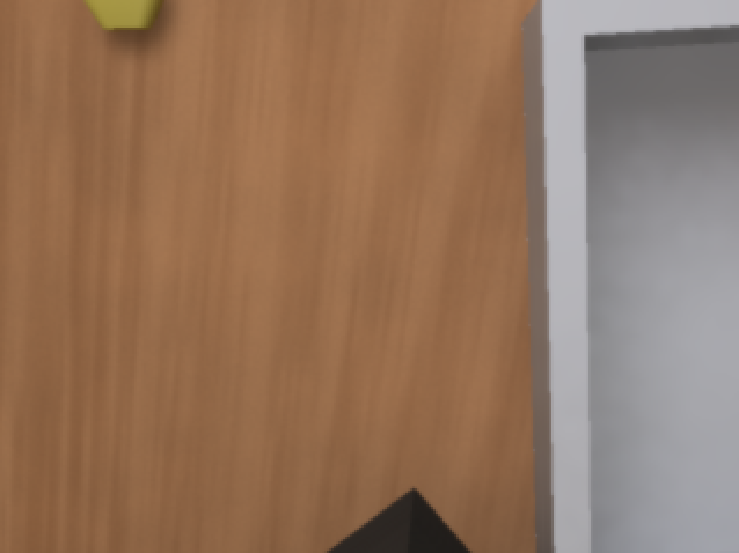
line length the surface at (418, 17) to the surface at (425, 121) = 2.2 cm
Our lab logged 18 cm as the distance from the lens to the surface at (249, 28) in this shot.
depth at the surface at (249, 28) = 18 cm
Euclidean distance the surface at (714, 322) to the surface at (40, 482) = 16.3 cm
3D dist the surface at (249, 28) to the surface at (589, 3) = 7.7 cm
